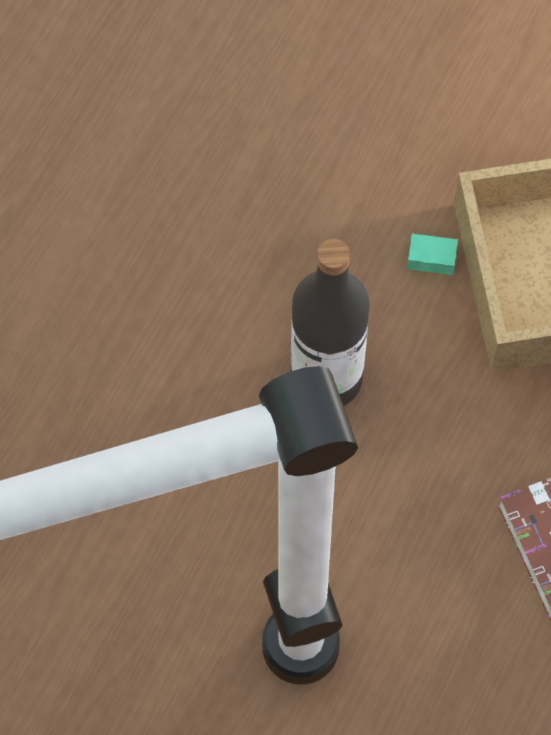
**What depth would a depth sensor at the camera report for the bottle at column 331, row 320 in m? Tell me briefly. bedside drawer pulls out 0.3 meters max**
Measured from the camera, the bottle at column 331, row 320 is 2.27 meters away.

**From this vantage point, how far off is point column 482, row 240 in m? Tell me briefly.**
The distance between the lens and point column 482, row 240 is 2.45 meters.

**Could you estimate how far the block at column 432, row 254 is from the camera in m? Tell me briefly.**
The distance from the camera to the block at column 432, row 254 is 2.51 meters.

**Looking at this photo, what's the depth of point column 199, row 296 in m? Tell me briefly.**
Point column 199, row 296 has a depth from the camera of 2.51 meters.

